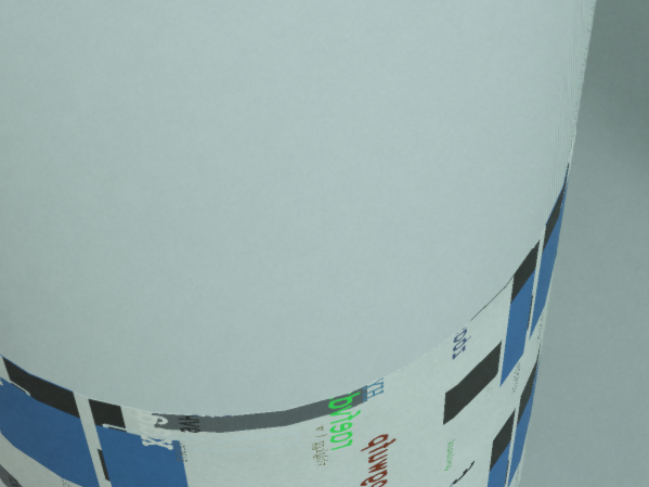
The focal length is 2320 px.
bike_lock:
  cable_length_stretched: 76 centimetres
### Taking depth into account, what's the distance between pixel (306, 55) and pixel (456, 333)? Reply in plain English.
Around 7.8 centimetres, point to point.

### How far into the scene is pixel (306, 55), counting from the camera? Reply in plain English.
Maybe 20 centimetres.

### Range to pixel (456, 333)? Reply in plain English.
I'd say 27.1 centimetres.

